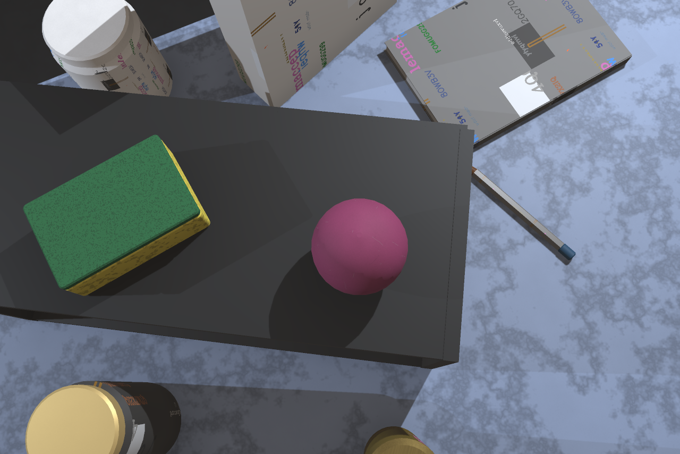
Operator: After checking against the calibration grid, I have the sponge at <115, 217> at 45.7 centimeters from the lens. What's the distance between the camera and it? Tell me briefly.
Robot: 45.7 centimeters, as you mentioned.
